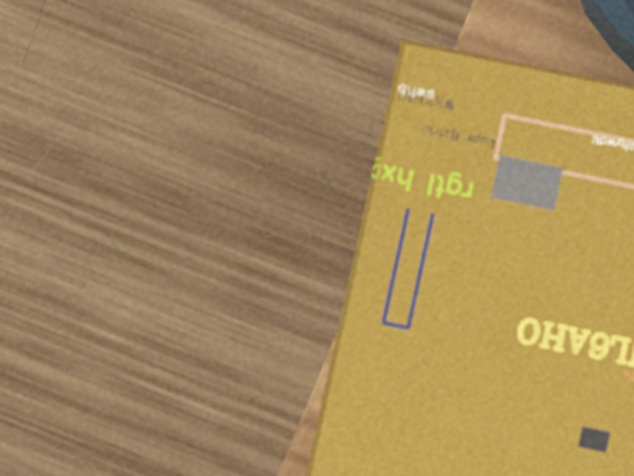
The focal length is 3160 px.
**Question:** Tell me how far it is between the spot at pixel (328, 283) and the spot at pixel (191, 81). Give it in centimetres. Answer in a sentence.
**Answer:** The straight-line distance between the spot at pixel (328, 283) and the spot at pixel (191, 81) is 11 cm.

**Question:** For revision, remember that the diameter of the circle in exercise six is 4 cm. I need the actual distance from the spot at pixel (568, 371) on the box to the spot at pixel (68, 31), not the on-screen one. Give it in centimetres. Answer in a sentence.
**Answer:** In the real scene, the spot at pixel (568, 371) on the box and the spot at pixel (68, 31) are separated by 99.3 cm, point to point.

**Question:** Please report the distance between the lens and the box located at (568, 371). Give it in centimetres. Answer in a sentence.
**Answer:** Seen from the camera, the box located at (568, 371) lies at a depth of 43.6 cm.

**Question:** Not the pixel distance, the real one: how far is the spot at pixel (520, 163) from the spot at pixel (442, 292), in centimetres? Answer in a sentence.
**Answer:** A string stretched from the spot at pixel (520, 163) to the spot at pixel (442, 292) would measure 2.1 cm.

